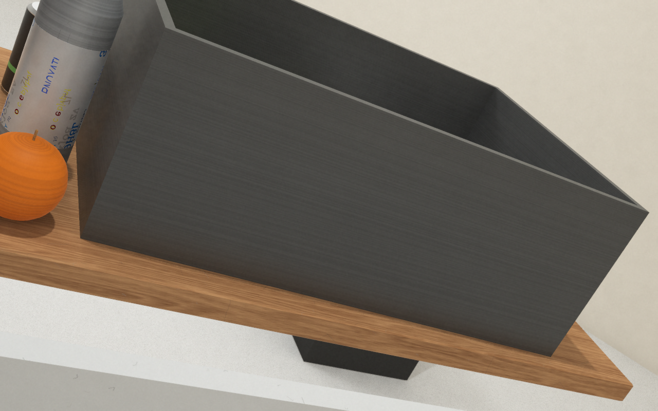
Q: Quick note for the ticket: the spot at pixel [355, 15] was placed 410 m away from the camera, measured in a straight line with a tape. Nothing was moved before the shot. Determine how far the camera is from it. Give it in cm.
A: 410 m can't be right. It looks like about 410 cm.
